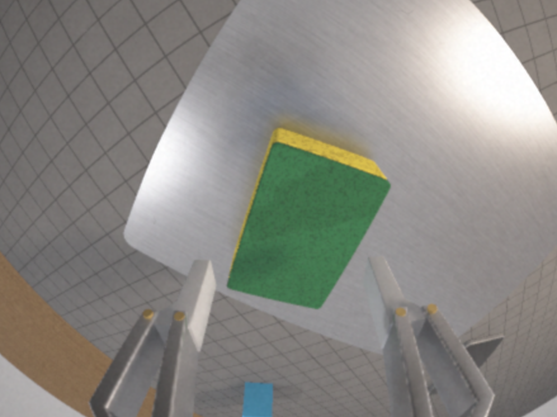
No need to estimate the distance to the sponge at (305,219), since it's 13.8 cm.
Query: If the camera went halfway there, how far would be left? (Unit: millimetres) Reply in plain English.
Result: Going by the figure you gave, it's 69 mm.
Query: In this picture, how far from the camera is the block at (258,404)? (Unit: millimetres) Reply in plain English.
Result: The range from the camera to the block at (258,404) is 252 mm.
